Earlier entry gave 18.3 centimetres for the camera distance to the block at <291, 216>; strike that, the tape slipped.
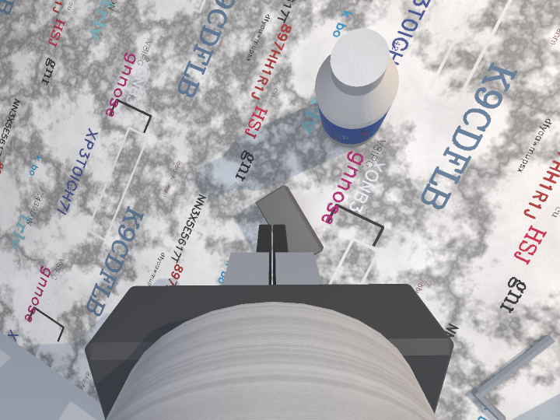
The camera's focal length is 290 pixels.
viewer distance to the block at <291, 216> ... 24.5 centimetres
